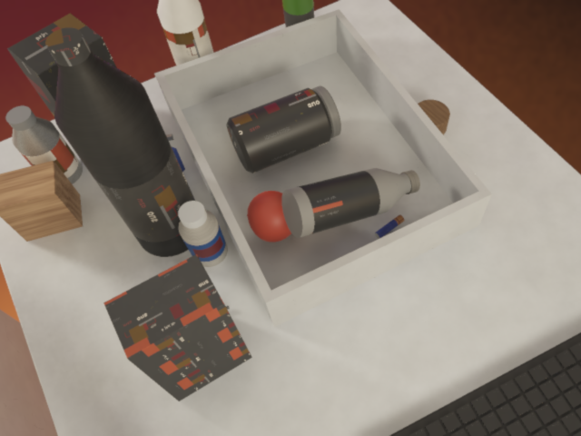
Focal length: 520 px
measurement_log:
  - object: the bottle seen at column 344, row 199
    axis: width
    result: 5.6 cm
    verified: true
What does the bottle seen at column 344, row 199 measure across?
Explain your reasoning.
Physical span ≈ 5.6 cm (your figure)
No estimate is needed, so the answer is 5.6 cm.
